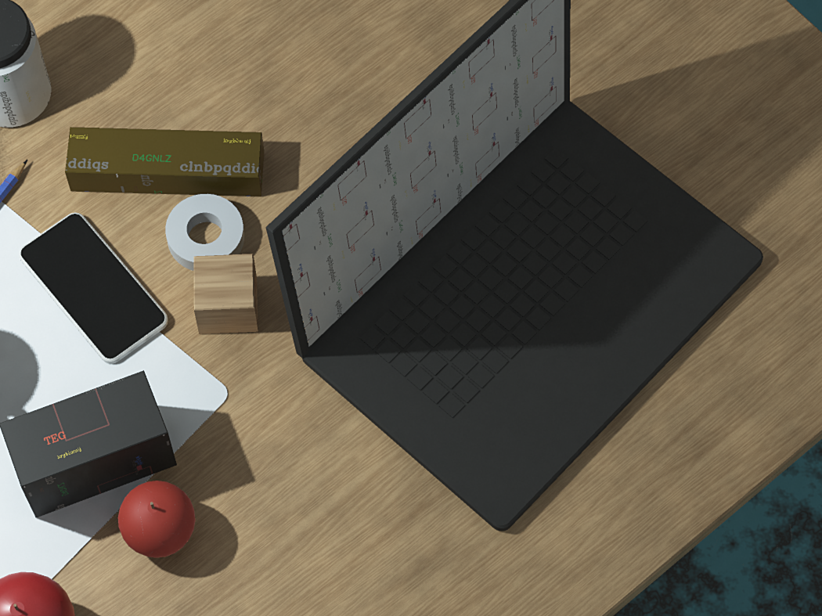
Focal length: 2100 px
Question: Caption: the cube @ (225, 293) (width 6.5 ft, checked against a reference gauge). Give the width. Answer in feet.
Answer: 6.5 ft can't be right. It looks like about 0.2 ft.

